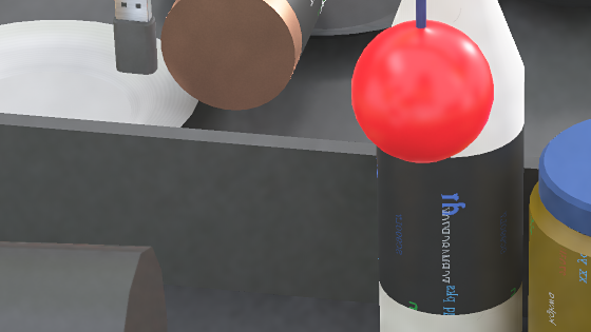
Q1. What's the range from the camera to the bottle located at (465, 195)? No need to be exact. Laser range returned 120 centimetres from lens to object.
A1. Using the given value, 120 centimetres.

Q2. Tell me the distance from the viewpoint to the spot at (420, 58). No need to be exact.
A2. It's 102 centimetres away.

